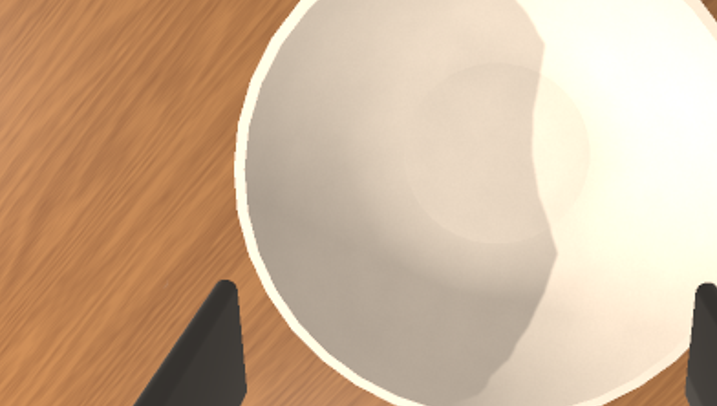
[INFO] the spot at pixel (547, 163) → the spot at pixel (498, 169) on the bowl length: 1.7 cm.
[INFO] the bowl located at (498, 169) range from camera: 25.4 cm.
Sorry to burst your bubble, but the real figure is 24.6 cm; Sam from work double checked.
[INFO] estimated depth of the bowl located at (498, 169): 24.6 cm.
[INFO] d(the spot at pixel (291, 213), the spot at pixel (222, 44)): 6.1 cm.
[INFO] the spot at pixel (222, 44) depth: 25.3 cm.
